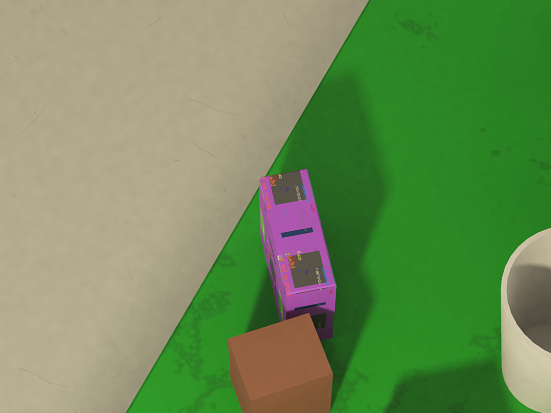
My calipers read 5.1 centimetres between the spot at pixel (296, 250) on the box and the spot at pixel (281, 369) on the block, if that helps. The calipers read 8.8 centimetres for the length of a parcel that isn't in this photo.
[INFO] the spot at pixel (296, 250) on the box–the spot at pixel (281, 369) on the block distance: 5.1 centimetres
